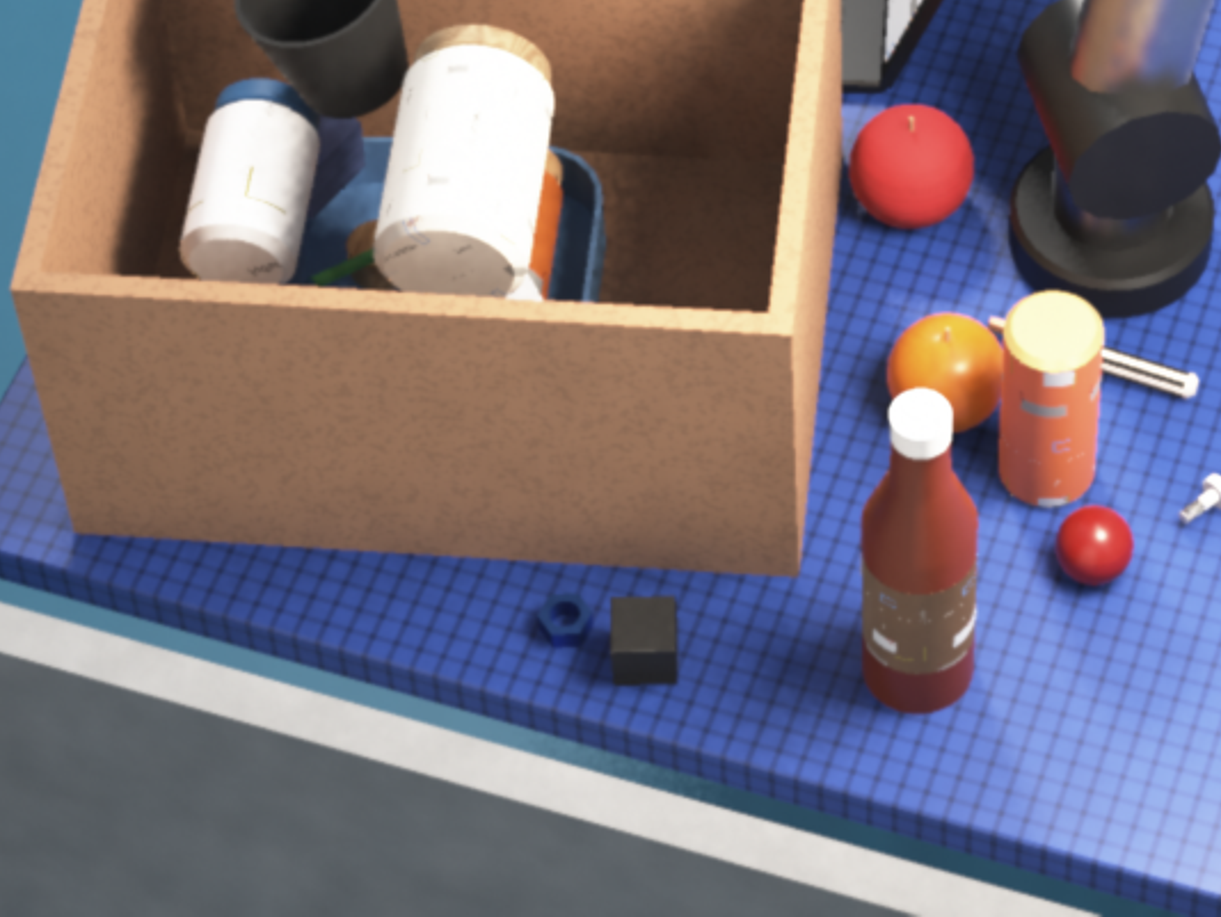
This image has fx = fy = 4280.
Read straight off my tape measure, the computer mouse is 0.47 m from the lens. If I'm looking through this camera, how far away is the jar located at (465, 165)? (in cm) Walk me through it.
Actual size ≈ 7.9 cm
Opposite edges: (391, 150), (540, 173)
Apparent size = sqrt((540 - 391)^2 + (173 - 150)^2) = 151 px
Distance from the camera = focal length * actual size / apparent size = 4280 * 7.9 / 151 = 223.9 cm
